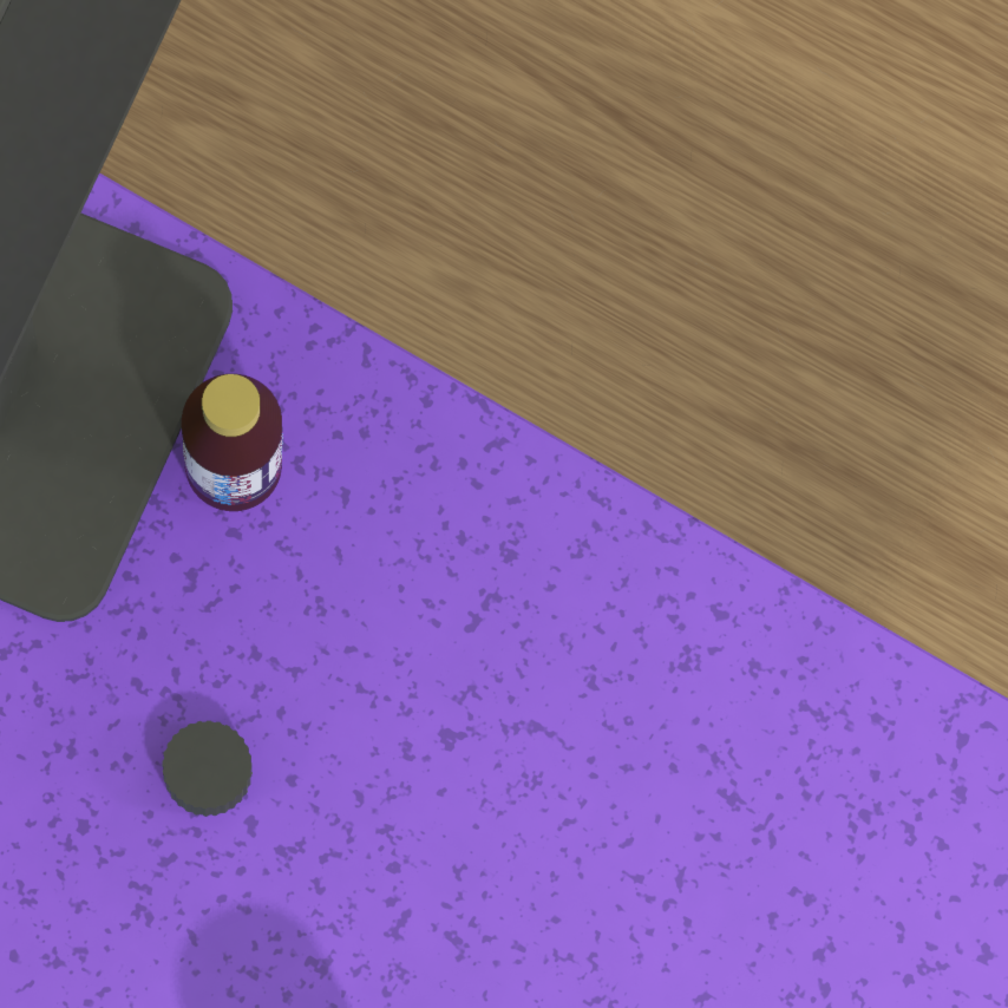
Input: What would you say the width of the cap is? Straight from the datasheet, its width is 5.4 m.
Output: 5.4 m can't be right. It looks like about 0.05 m.
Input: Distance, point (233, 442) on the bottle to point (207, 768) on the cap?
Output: 0.18 m
